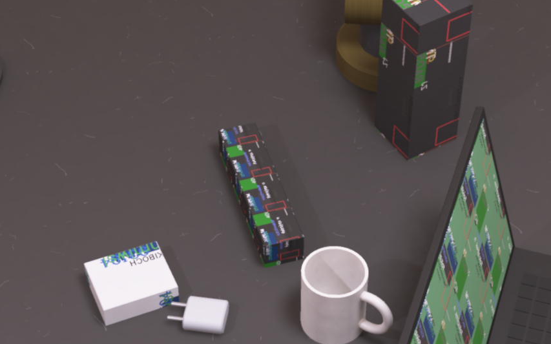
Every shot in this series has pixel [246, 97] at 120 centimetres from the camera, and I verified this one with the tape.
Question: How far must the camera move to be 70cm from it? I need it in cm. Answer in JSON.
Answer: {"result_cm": 50}

